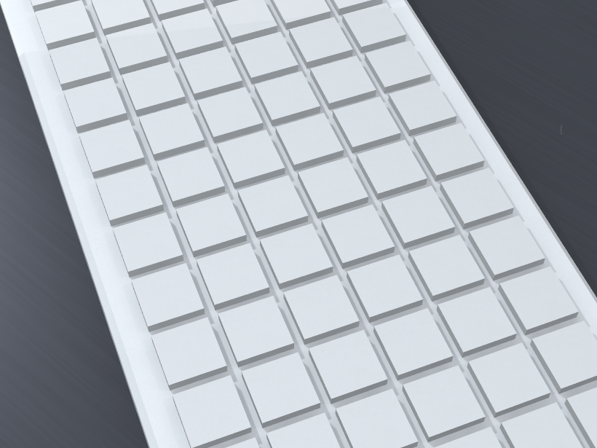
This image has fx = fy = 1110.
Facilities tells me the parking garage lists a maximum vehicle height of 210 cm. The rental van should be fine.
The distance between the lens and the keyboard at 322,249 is 31.5 cm.
